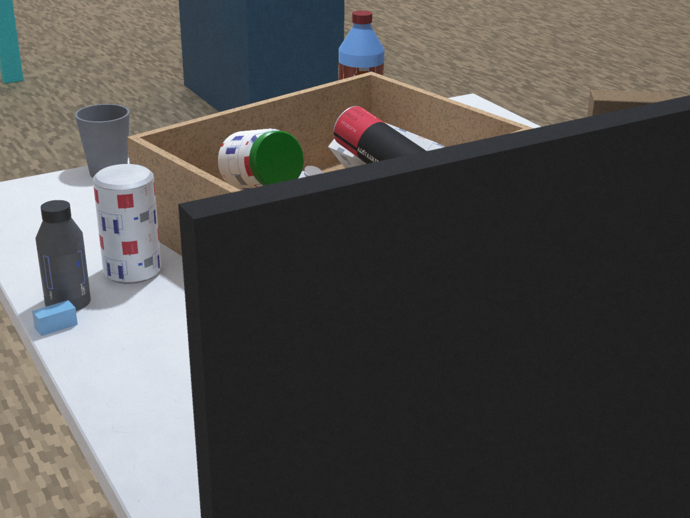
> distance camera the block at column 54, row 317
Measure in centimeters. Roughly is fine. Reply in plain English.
107 cm, roughly.
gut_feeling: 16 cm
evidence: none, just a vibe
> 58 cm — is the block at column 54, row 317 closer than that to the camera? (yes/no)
no
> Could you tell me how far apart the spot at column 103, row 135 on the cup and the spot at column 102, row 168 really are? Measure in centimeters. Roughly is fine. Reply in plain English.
Approximately 5 cm.
